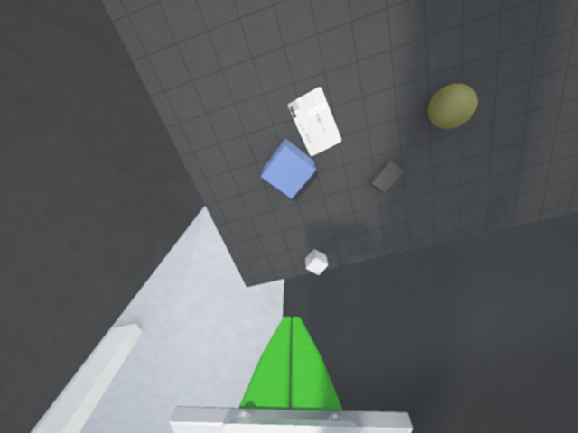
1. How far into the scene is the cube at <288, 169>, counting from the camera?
35 centimeters
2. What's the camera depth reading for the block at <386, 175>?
39.1 centimeters
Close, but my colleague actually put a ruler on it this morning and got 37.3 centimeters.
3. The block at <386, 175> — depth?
37.3 centimeters
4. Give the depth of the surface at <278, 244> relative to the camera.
45.7 centimeters
